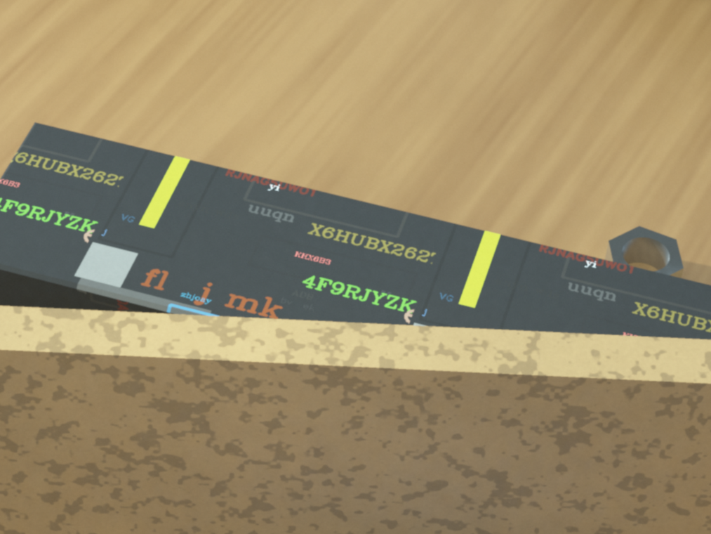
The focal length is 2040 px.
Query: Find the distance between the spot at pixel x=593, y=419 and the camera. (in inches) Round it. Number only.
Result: 14
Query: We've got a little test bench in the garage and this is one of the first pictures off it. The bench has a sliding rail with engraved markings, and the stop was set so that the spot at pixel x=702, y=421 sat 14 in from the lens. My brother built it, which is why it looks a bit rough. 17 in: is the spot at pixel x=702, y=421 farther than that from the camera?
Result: no
